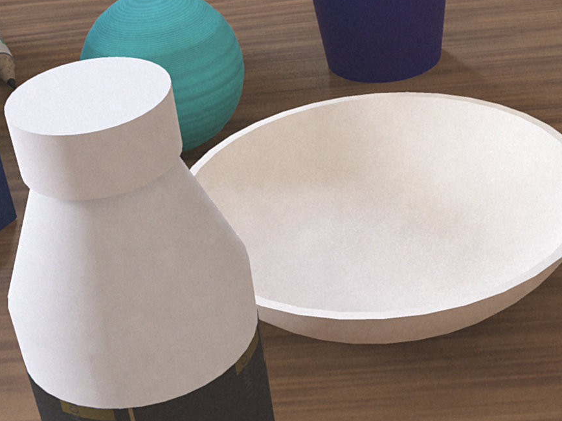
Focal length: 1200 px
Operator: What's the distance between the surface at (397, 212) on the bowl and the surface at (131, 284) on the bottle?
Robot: 0.203 metres
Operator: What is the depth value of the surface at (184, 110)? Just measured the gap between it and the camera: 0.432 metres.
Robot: 0.432 metres
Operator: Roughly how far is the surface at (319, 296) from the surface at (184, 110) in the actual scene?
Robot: 0.1 metres
